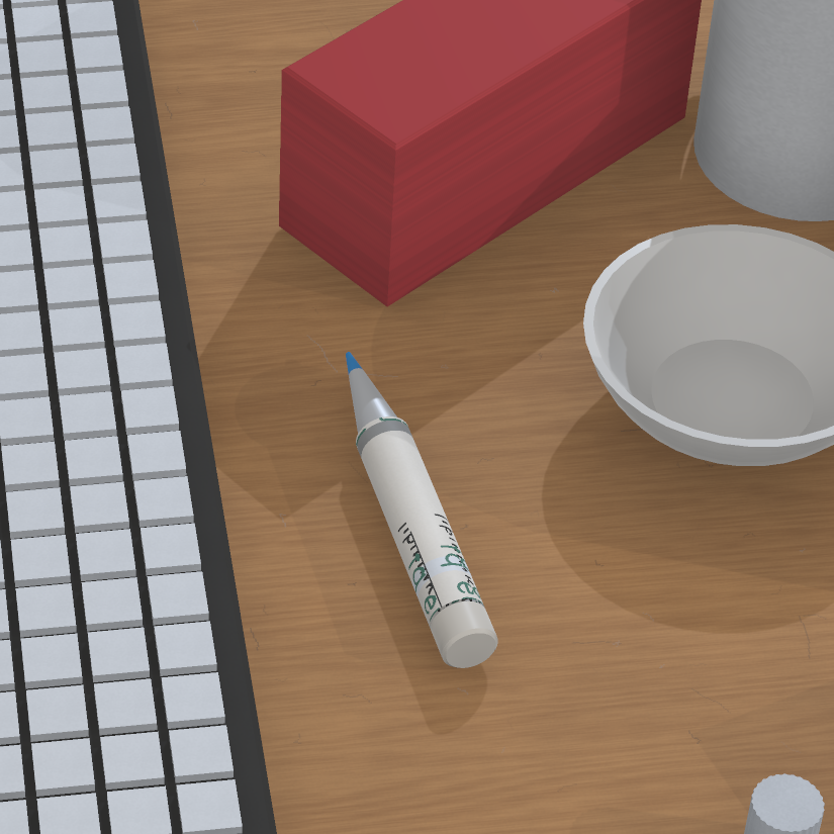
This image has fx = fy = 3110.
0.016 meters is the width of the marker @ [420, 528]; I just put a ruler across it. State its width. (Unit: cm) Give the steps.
Real size ≈ 1.6 cm, as given
No estimate is needed, so the answer is 1.6 cm.
